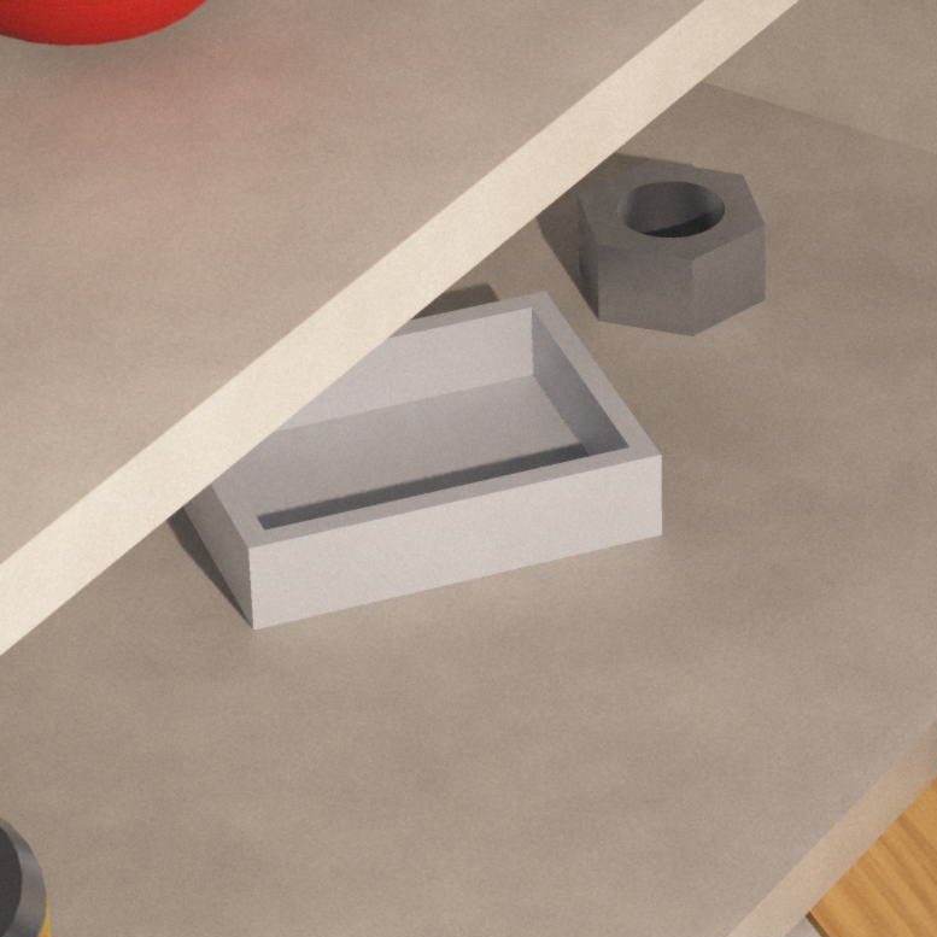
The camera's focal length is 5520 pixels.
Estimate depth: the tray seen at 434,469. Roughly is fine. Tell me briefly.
About 119cm from the camera.
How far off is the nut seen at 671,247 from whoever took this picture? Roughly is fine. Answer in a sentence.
That's 123cm.
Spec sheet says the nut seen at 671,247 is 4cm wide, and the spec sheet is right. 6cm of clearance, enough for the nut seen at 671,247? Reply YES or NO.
YES.
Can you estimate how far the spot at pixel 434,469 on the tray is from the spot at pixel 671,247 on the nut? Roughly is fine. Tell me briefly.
8cm
